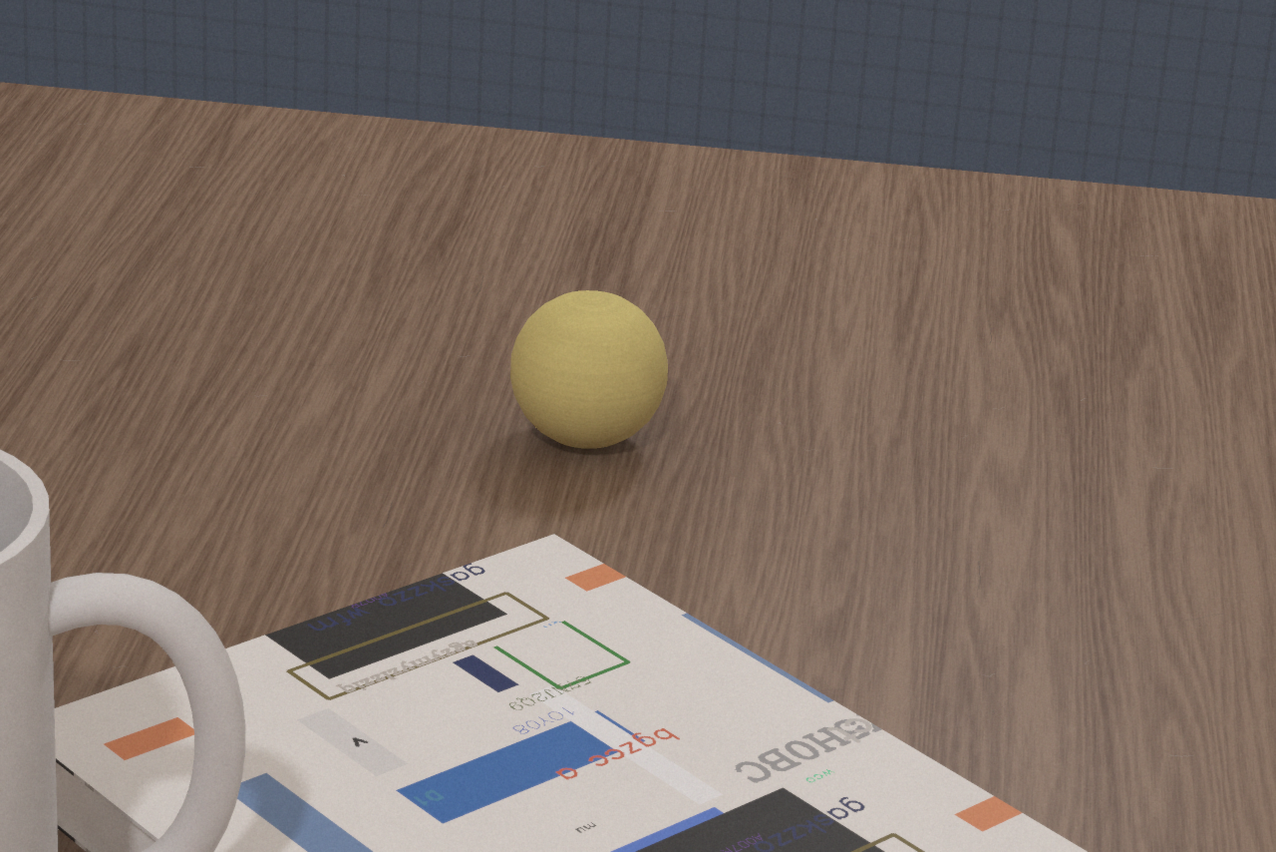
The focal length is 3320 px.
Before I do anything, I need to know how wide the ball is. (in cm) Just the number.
4.2
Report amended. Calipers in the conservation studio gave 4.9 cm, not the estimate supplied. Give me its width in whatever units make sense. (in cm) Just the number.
4.9
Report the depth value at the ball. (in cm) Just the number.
102.5
